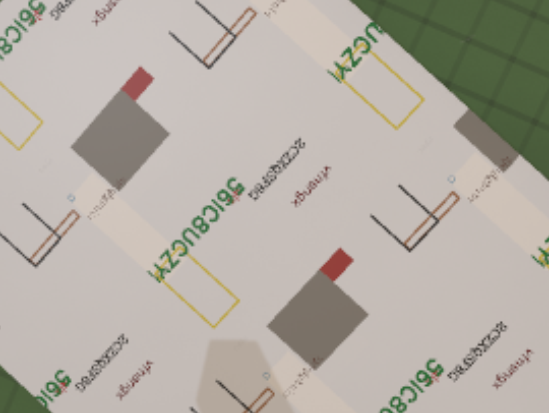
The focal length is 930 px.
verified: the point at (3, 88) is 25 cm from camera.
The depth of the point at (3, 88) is 25 cm.
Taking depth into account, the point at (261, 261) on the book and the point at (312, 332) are 2.4 cm apart.
